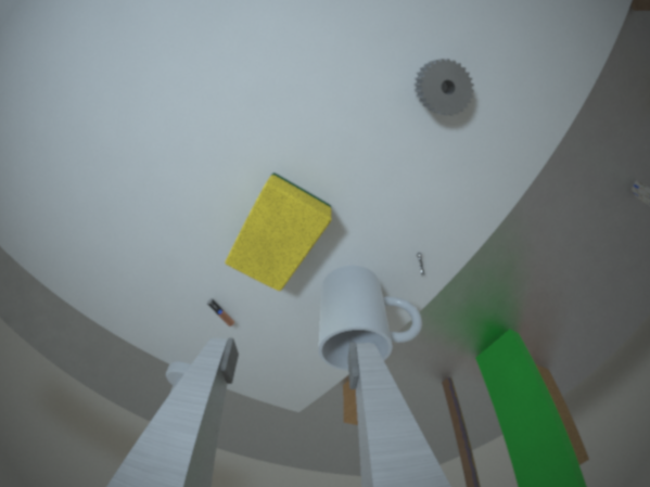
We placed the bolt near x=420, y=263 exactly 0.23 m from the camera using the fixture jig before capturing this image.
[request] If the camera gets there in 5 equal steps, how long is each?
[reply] 0.046 m
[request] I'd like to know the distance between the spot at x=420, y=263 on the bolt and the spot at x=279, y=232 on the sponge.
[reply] 0.12 m
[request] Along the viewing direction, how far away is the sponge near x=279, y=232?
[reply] 0.195 m
